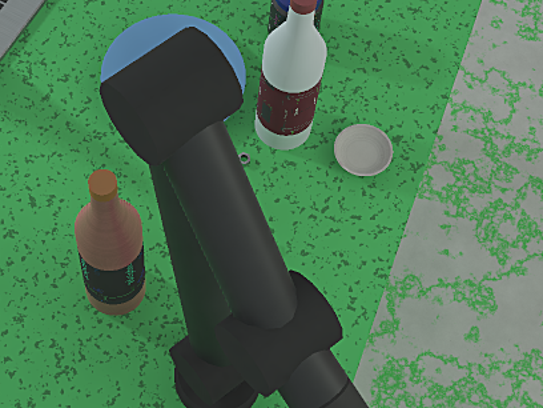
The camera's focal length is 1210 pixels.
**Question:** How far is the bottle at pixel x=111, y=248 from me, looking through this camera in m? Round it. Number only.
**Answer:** 1.32

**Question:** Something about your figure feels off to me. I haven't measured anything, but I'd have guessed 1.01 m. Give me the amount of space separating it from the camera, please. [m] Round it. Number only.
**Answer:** 1.32

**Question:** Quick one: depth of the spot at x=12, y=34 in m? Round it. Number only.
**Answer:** 1.64

